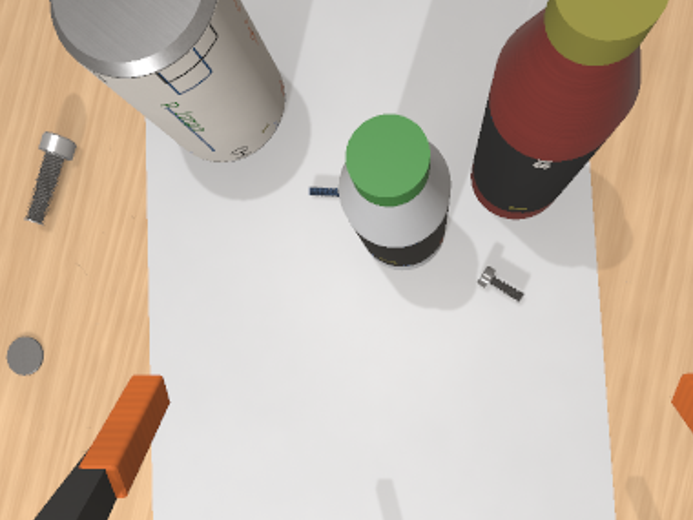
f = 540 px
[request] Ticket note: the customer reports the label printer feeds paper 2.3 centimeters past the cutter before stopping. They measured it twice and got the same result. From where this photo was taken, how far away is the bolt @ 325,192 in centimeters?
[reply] ~31.6 centimeters.
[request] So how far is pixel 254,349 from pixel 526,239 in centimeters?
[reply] ~16.7 centimeters.
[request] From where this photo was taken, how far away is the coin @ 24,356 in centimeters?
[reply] ~33.3 centimeters.
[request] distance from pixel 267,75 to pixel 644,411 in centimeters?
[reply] ~26.8 centimeters.
